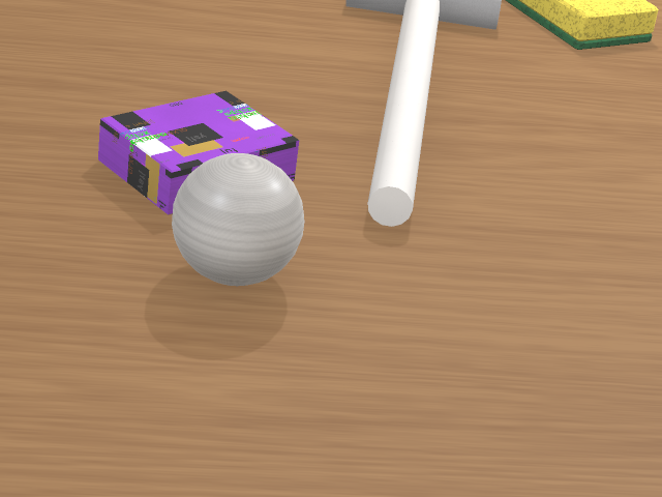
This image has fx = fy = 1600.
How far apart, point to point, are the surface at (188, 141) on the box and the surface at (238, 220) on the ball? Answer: I get 12.8 centimeters.
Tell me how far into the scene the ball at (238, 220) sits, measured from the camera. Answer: Somewhere near 77.6 centimeters.
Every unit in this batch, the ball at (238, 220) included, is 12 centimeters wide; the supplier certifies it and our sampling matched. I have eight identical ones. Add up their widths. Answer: Going by the figure you gave, it's 96 centimeters.
